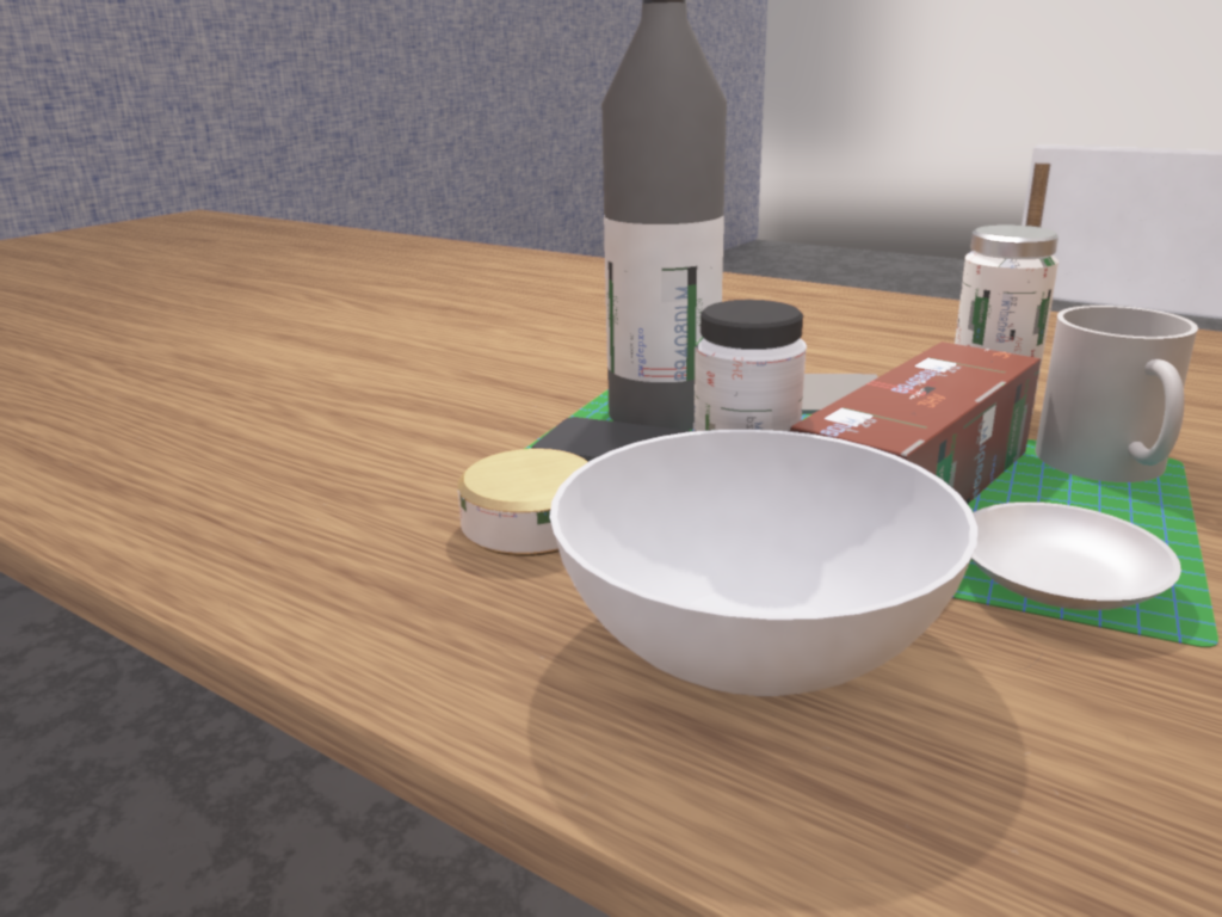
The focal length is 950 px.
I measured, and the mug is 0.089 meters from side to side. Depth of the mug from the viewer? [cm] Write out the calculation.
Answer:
Physical size = 8.9 cm (as stated)
Edge pixels: (1046, 382), (1184, 405)
Apparent size = √((1184 − 1046)² + (405 − 382)²) = 140 px
Depth = focal length × physical size / apparent size = 950 × 8.9 / 140 = 60.4 cm
